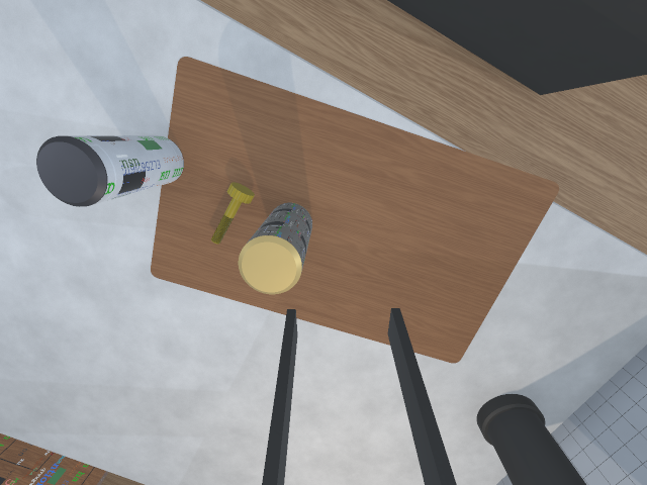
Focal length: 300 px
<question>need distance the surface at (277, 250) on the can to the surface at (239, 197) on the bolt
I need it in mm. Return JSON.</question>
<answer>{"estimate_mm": 123}</answer>
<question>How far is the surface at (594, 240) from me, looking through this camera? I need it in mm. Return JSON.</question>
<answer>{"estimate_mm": 369}</answer>
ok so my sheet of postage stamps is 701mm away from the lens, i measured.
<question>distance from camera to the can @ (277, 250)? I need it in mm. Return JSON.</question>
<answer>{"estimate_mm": 242}</answer>
